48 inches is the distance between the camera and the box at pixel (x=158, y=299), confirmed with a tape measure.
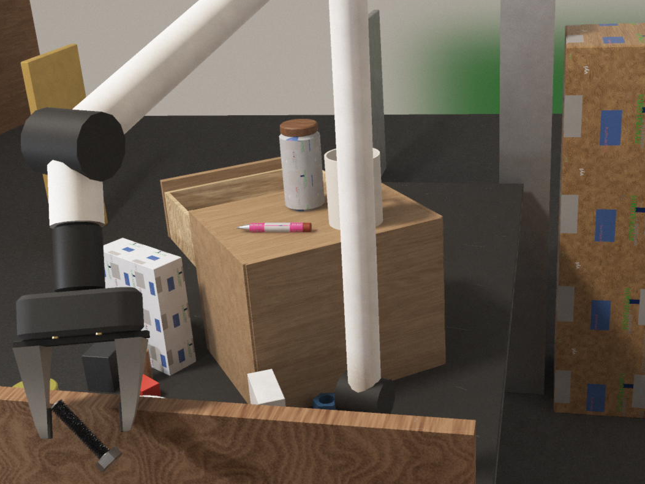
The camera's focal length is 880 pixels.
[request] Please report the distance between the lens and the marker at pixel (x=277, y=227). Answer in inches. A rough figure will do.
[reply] 45 inches
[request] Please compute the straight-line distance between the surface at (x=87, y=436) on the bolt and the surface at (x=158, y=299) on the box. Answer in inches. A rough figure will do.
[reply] 25 inches
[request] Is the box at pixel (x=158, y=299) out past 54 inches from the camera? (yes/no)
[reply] no
